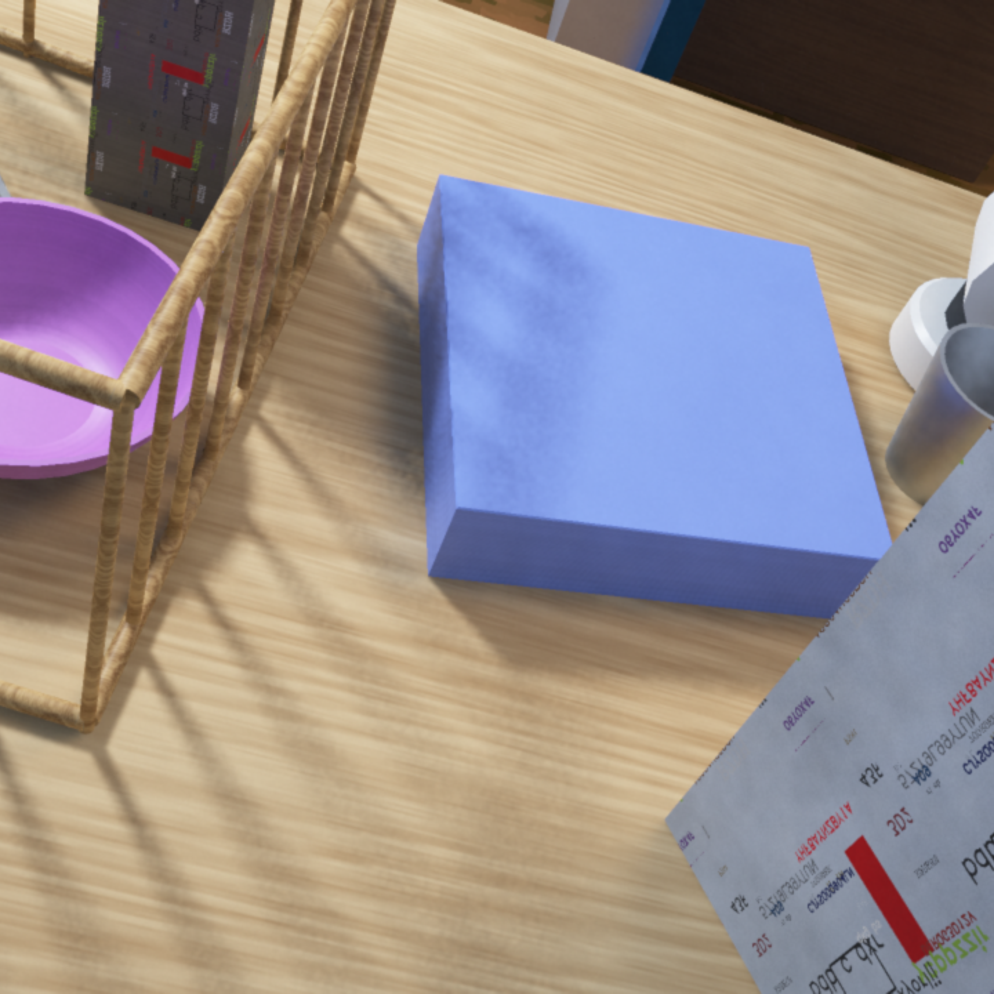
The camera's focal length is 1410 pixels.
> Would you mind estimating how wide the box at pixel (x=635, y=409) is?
23 cm.
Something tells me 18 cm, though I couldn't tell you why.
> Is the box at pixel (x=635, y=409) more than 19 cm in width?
Yes.
